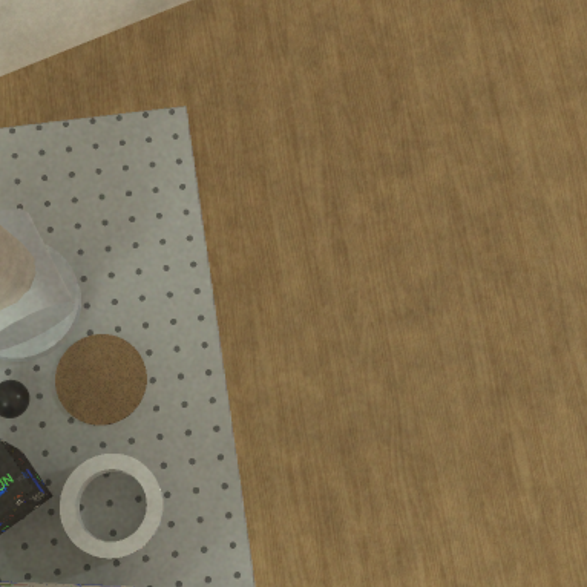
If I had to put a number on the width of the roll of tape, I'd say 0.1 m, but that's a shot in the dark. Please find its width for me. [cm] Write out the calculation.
Distance from the camera ≈ 119.2 cm
Endpoints: (60, 505), (163, 505)
Span in the image = 163 - 60 = 103 px
Focal length ≈ 1120 px
Physical span = distance from the camera * span in the image / focal length = 119.2 * 103 / 1120 = 11.0 cm
